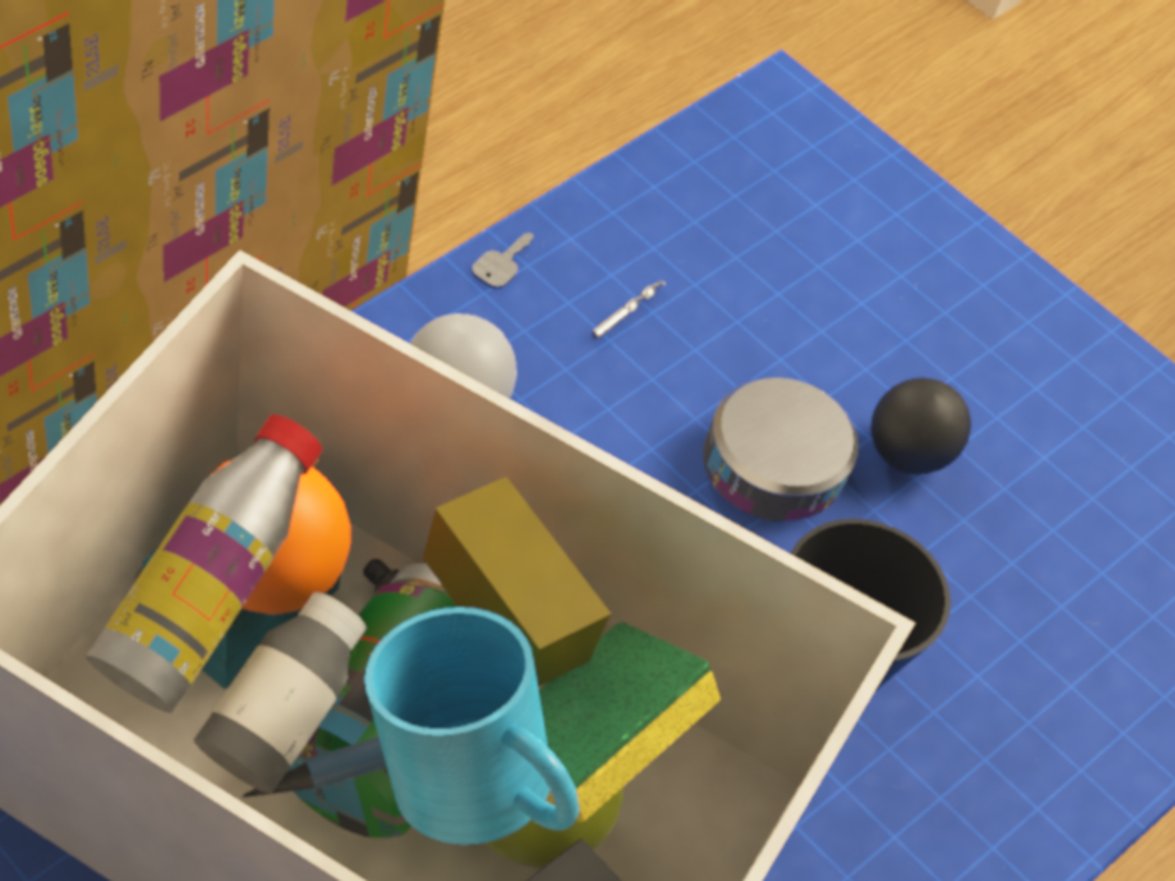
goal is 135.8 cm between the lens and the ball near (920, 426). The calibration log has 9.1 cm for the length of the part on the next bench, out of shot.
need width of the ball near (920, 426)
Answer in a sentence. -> Measured across, the ball near (920, 426) comes to 5.5 cm.
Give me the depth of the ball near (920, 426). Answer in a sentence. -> Along the camera's viewing axis, the ball near (920, 426) is 110.4 cm out.
